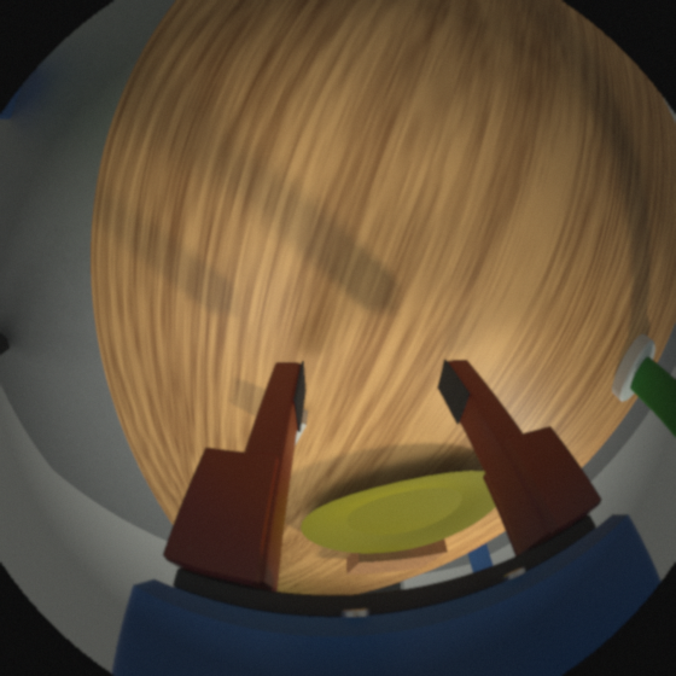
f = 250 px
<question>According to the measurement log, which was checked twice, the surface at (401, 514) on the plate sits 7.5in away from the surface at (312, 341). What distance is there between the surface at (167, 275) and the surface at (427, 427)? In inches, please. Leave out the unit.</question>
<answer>6.1</answer>
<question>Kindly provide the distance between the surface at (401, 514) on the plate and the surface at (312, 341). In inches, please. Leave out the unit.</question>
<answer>7.5</answer>
